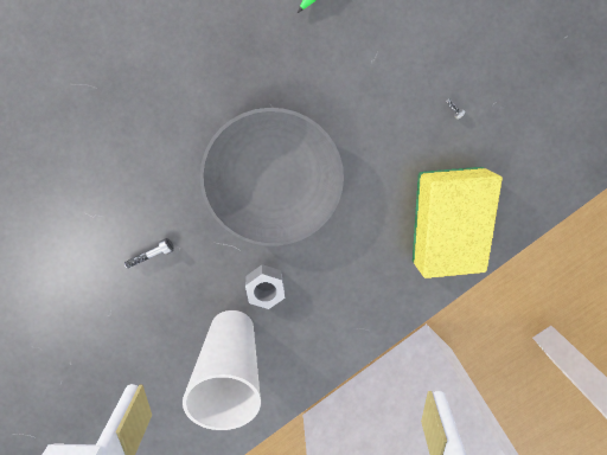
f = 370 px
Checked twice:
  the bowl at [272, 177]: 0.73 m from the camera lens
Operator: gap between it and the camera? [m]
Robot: 0.73 m
